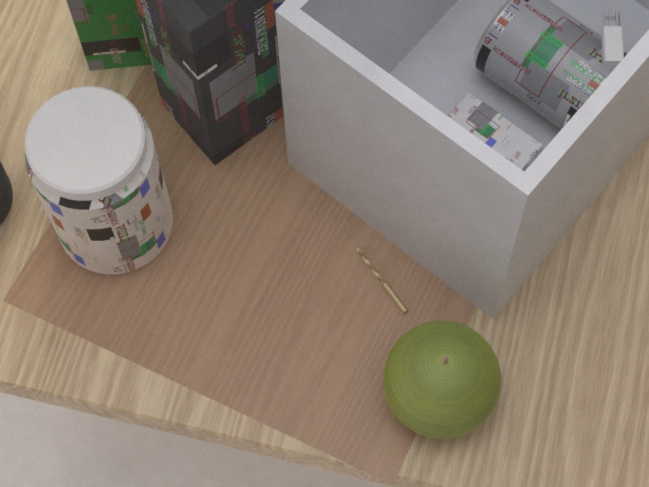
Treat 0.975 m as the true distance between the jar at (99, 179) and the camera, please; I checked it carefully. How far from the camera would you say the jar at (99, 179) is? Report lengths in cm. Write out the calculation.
Distance = 97.5 cm (from the question)
No estimate is needed, so the answer is 97.5 cm.
